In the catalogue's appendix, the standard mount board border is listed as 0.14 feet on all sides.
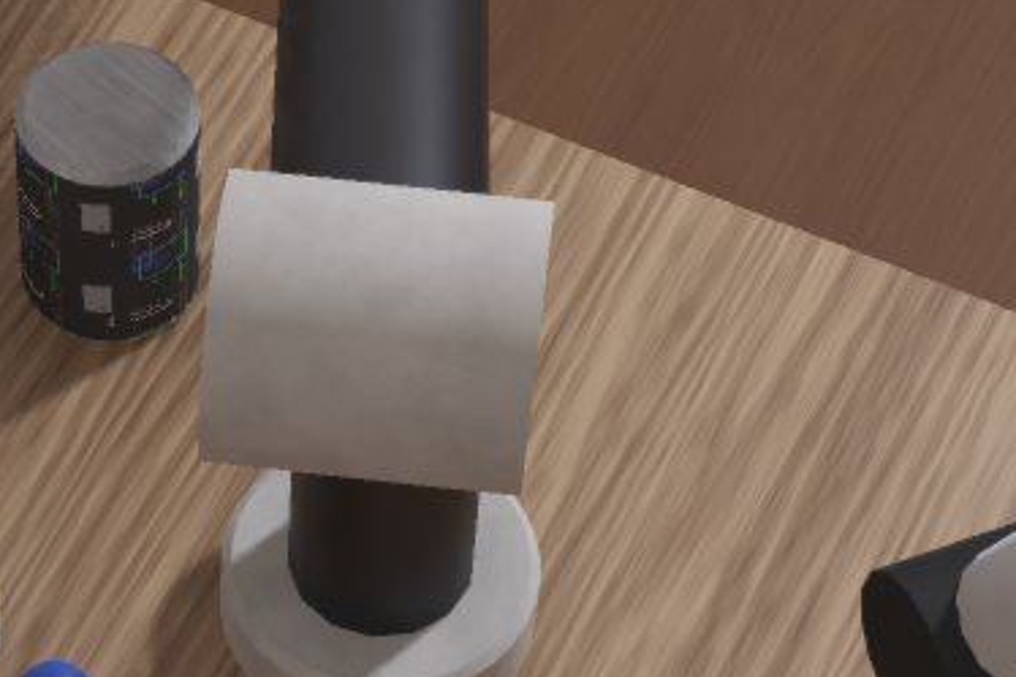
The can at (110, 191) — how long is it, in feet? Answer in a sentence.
That's around 0.4 feet.

